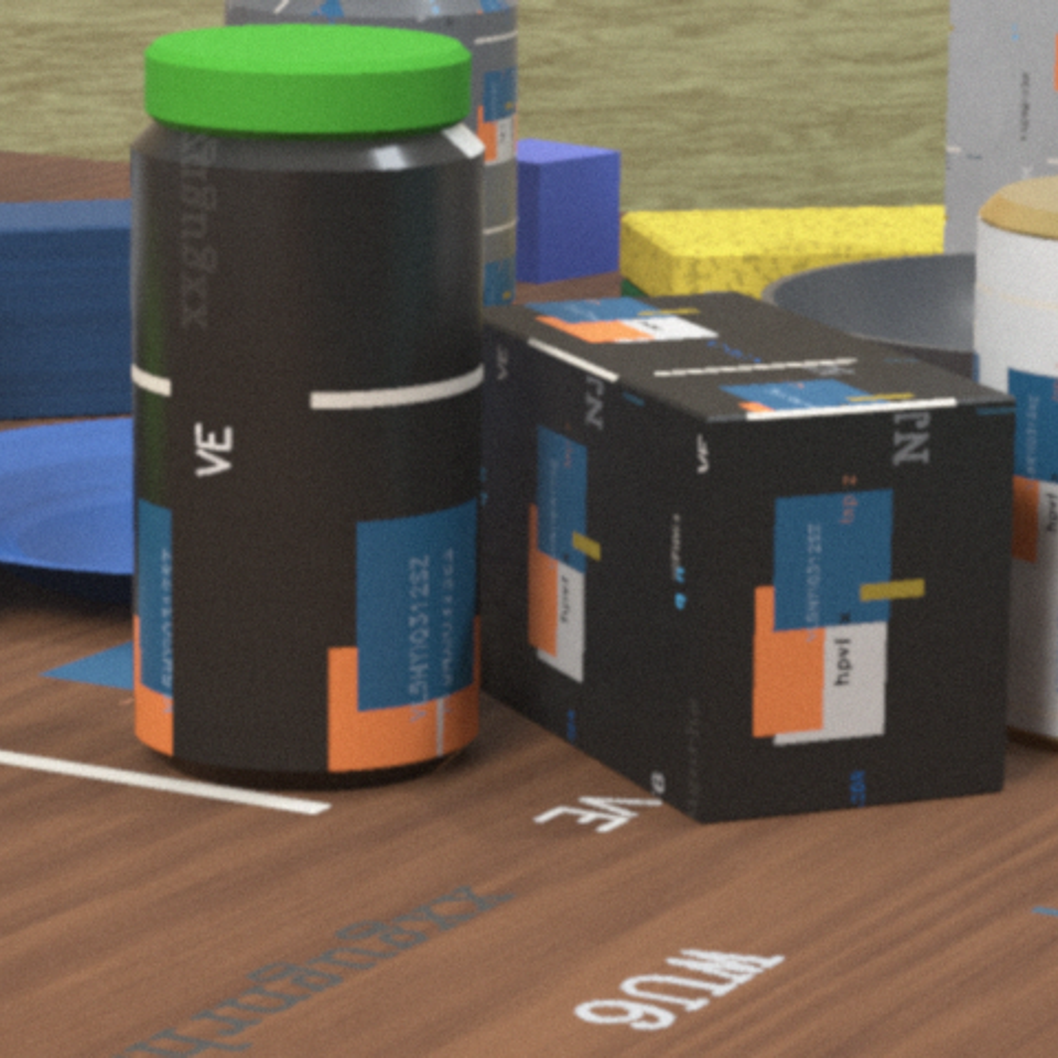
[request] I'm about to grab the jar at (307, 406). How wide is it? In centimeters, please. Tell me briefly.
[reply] Looks like 6.7 centimetres.
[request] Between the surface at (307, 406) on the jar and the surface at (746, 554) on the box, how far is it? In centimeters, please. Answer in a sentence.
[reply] That's roughly 8.8 centimetres.
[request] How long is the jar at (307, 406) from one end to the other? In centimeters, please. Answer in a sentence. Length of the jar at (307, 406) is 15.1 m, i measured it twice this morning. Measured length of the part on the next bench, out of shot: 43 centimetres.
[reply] I think there's been a mix-up: it looks like 15.1 centimetres, not 15.1 m.
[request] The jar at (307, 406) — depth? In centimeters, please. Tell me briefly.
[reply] Roughly 95.9 centimetres.
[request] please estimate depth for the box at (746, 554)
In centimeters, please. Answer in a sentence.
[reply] I'd estimate 95.5 centimetres.
